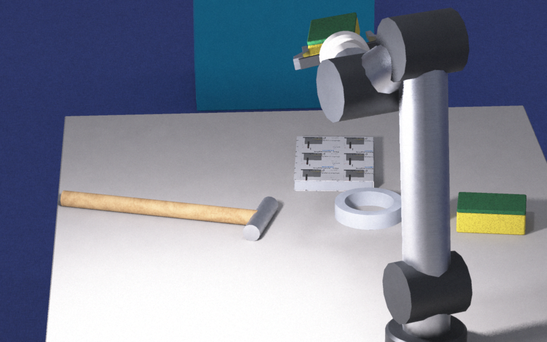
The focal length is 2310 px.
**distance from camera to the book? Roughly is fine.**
3.7 m

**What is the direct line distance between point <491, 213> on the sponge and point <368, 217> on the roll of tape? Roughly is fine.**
0.2 m

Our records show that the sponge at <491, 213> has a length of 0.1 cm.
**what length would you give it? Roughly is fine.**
That 0.1 cm doesn't fit this picture. I'd estimate 0.1 m.

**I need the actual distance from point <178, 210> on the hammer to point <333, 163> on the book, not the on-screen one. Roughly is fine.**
0.3 m

